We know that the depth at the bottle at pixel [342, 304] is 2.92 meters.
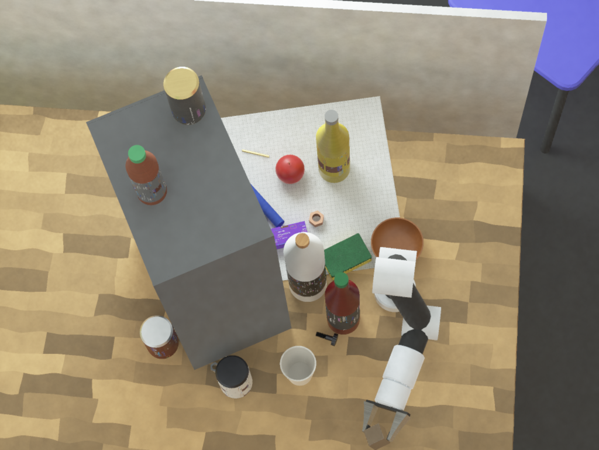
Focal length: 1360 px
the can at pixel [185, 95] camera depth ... 2.49 meters
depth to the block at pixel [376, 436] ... 2.89 meters
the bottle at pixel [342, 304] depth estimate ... 2.92 meters
